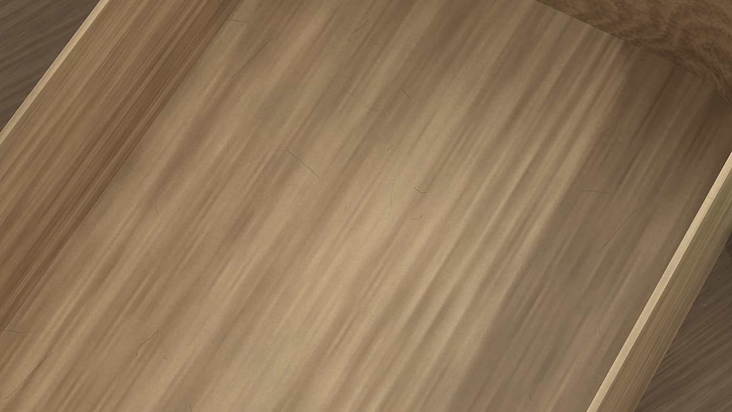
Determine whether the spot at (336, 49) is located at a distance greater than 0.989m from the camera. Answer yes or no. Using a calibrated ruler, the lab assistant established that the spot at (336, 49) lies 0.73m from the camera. no
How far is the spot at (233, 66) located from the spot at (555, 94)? ~0.102m
